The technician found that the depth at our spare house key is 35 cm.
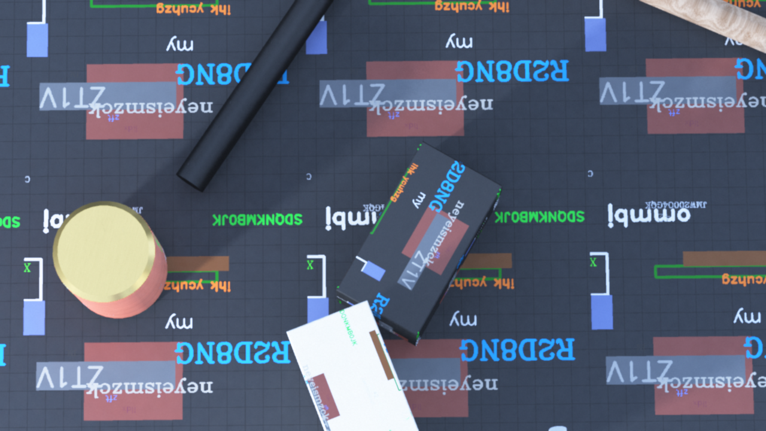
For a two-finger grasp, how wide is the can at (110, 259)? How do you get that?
Distance from the camera ≈ 178.4 cm
Endpoints: (75, 295), (147, 223)
Size in the image = √((147 - 75)² + (295 - 223)²) = 102 px
Focal length ≈ 2480 px
Physical size = distance from the camera × size in the image / focal length = 178.4 × 102 / 2480 = 7.3 cm
